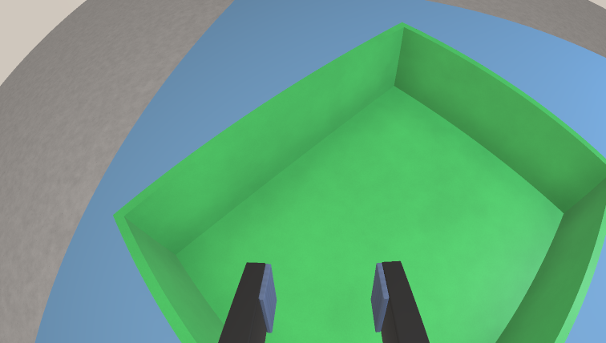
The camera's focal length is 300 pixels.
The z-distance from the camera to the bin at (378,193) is 242 millimetres.
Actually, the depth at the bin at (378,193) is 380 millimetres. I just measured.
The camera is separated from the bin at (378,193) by 380 millimetres.
